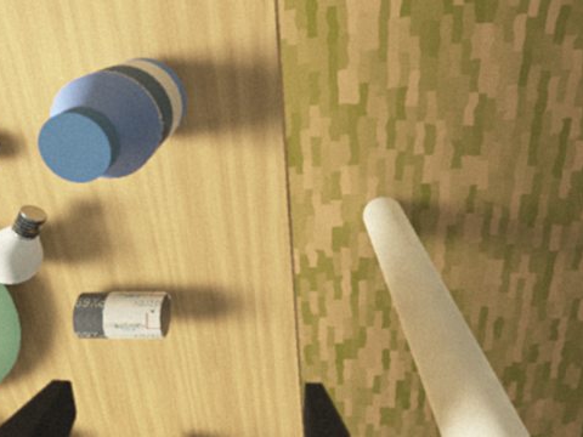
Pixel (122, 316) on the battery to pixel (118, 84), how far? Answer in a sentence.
I'd say 17.4 cm.

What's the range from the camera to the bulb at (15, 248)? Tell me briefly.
Close to 30.6 cm.

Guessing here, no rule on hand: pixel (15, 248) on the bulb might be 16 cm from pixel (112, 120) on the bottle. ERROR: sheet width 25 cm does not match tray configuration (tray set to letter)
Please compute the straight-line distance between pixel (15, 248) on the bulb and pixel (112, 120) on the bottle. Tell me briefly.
About 15.5 cm apart.

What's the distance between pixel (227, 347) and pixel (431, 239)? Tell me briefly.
roughly 88.5 cm

